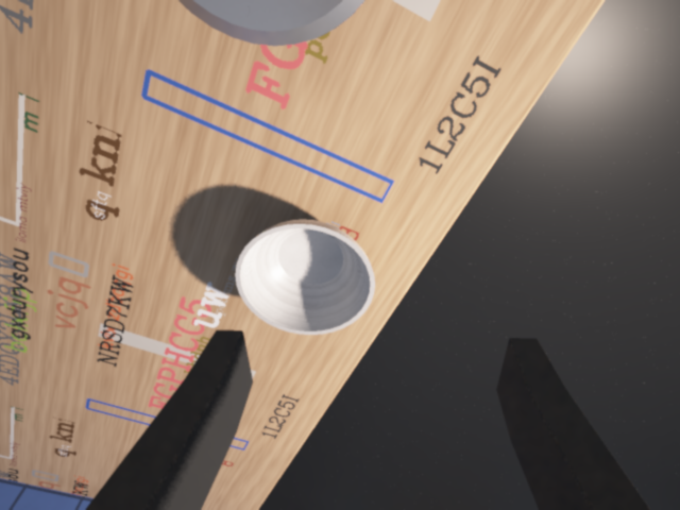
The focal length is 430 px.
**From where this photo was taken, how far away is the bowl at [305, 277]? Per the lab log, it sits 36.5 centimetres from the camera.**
36.5 centimetres.

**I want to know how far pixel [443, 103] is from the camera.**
28.3 centimetres.

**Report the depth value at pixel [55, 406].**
48.9 centimetres.

